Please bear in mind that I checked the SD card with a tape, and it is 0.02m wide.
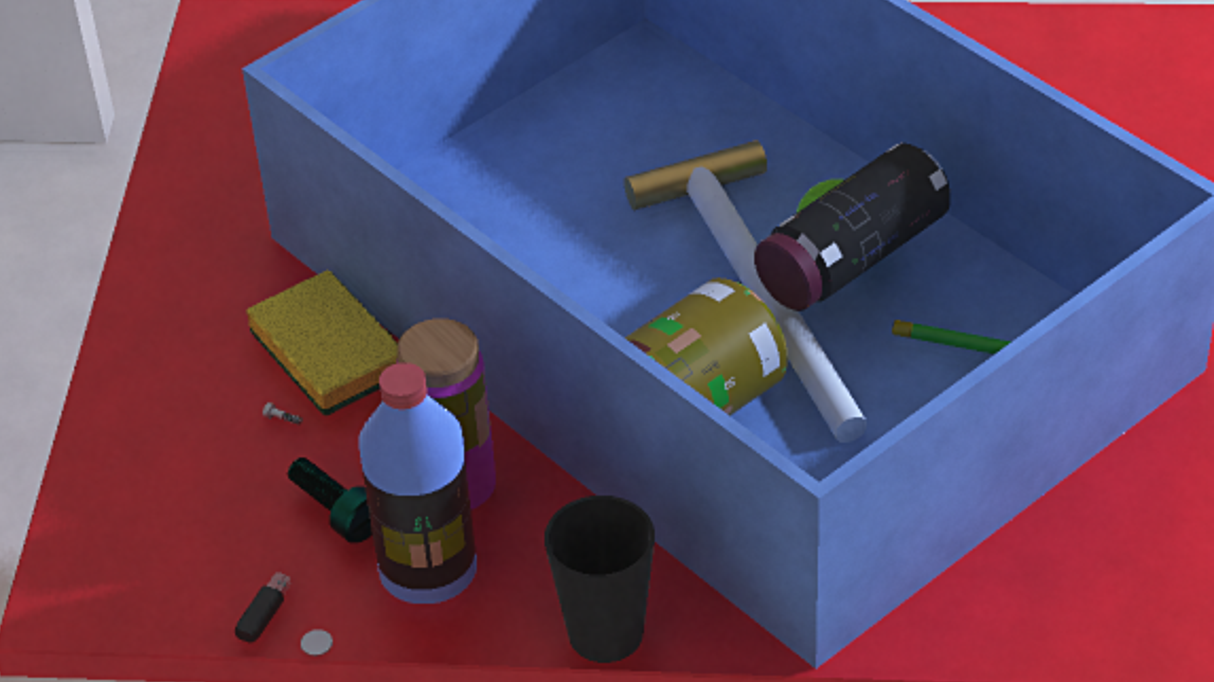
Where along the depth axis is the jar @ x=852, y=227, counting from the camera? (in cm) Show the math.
Real size ≈ 6.1 cm
Edge pixels: (829, 192), (877, 262)
Size in pixels = √((877 − 829)² + (262 − 192)²) = 85 px
Focal length ≈ 2800 px
Distance from the camera = focal length × real size / size in pixels = 2800 × 6.1 / 85 = 200.9 cm
